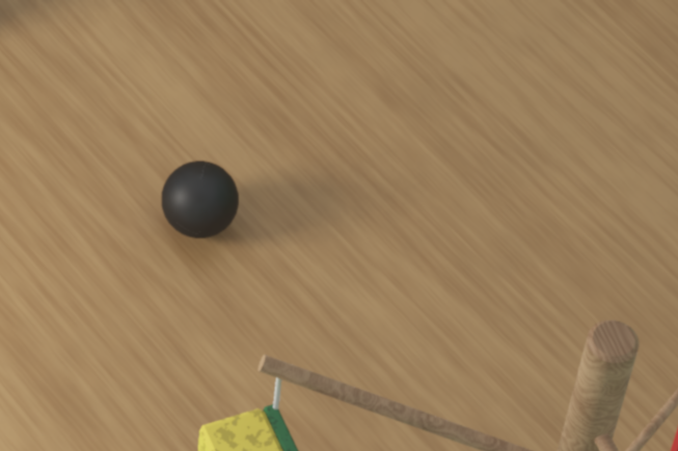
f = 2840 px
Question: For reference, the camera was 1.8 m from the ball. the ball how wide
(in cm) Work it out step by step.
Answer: Distance from the camera = 180.0 cm (as stated)
Edge pixels: (172, 172), (227, 226)
Size in the image = √((227 - 172)² + (226 - 172)²) = 77 px
Real size = distance from the camera × size in the image / focal length = 180.0 × 77 / 2840 = 4.9 cm
